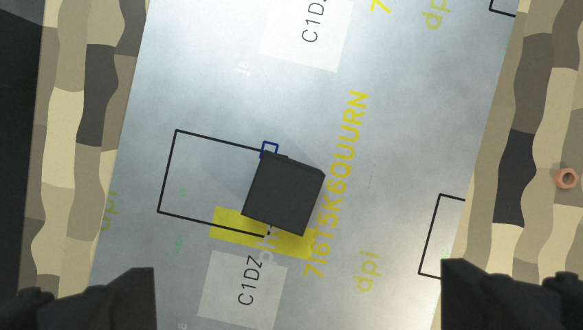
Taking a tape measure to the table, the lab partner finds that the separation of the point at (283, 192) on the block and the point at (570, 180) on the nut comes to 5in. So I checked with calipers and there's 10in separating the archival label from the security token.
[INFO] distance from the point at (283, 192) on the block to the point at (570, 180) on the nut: 5in
